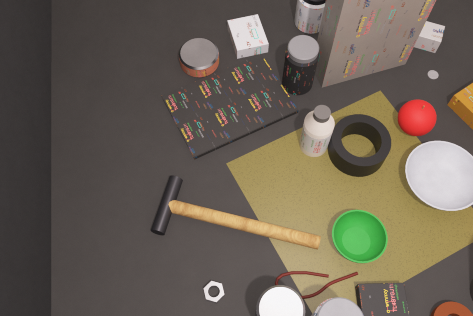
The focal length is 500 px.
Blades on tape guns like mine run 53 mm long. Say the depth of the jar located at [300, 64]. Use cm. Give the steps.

Actual span ≈ 12.7 cm
Edges: (294, 94), (306, 35)
Span in pixels = √((306 − 294)² + (94 − 35)²) = 60 px
Depth = focal length × actual span ÷ span in pixels = 500 × 12.7 ÷ 60 = 105.8 cm
